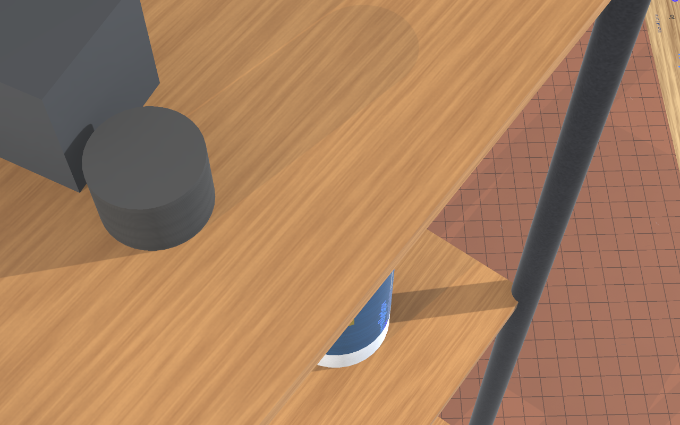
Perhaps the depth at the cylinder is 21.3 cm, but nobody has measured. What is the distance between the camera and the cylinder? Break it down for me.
True size ≈ 2.9 cm
Edge pixels: (91, 194), (209, 163)
Size in the image = sqrt((209 - 91)^2 + (194 - 163)^2) = 122 px
Focal length ≈ 1040 px
Distance from the camera = focal length * true size / size in the image = 1040 * 2.9 / 122 = 24.7 cm
